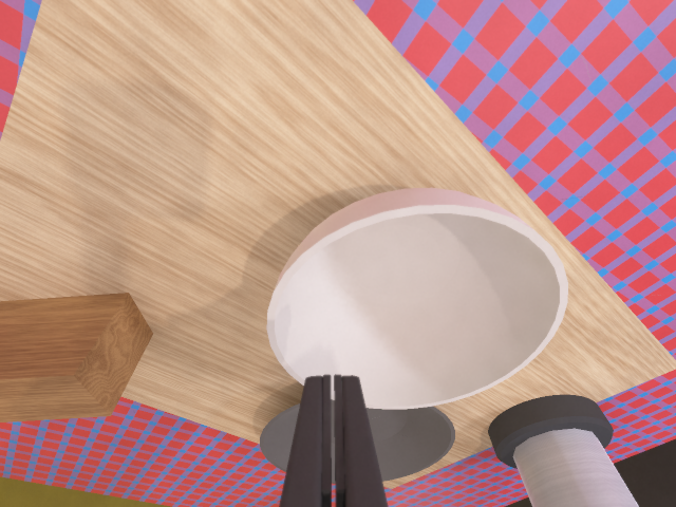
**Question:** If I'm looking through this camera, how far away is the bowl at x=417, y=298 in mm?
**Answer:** 193 mm

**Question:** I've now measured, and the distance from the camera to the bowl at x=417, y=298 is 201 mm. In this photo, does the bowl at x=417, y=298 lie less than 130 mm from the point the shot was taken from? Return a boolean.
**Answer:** false

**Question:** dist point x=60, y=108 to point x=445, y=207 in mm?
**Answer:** 156 mm

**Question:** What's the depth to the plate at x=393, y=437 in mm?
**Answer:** 304 mm

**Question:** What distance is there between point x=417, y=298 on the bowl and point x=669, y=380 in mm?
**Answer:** 235 mm

